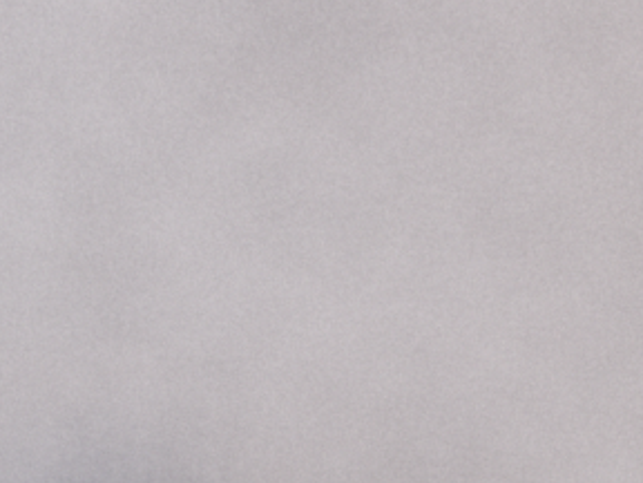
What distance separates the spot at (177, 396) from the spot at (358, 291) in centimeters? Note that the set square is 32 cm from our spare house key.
roughly 3.5 cm
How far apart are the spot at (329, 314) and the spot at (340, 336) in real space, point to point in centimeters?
Close to 0.4 cm.
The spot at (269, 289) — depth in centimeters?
About 19.9 cm from the camera.
